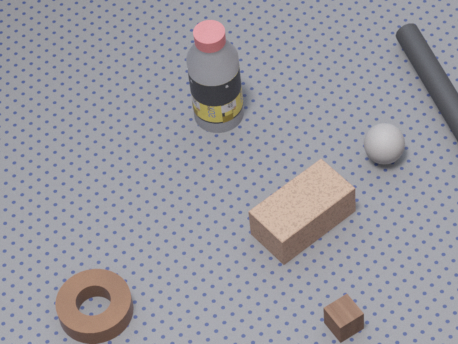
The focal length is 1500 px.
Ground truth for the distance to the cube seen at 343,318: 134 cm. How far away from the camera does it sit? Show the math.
Distance ≈ 134.0 cm (your figure)
No estimate is needed, so the answer is 134.0 cm.
